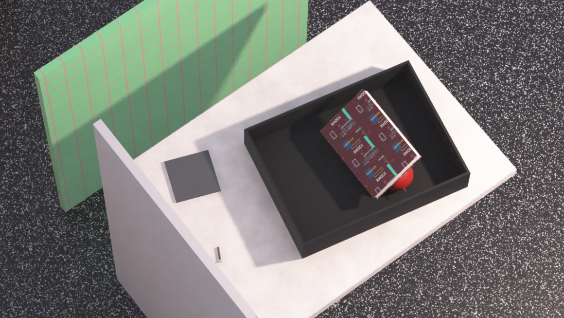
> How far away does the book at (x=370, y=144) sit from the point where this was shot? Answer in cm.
487 centimetres
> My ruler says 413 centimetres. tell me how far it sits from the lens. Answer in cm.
413 centimetres
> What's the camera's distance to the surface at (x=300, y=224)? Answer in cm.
415 centimetres
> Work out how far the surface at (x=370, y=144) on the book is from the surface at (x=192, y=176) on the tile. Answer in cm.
34 centimetres
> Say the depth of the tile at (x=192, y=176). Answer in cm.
418 centimetres
